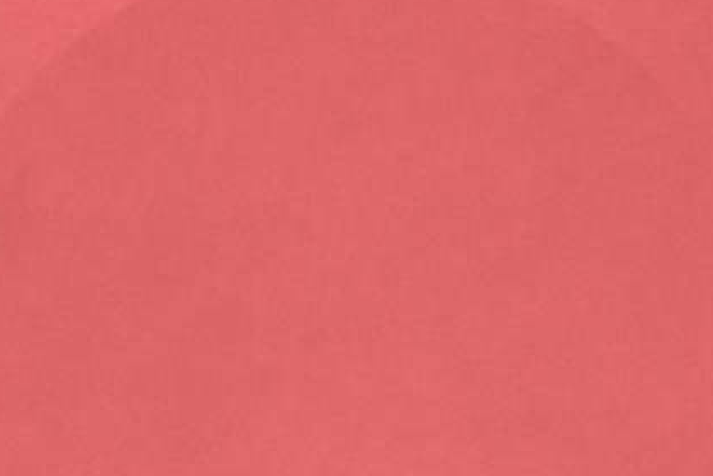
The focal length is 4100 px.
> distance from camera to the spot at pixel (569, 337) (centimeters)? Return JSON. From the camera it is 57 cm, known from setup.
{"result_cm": 57}
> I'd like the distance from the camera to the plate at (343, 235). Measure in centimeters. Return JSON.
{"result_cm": 57.5}
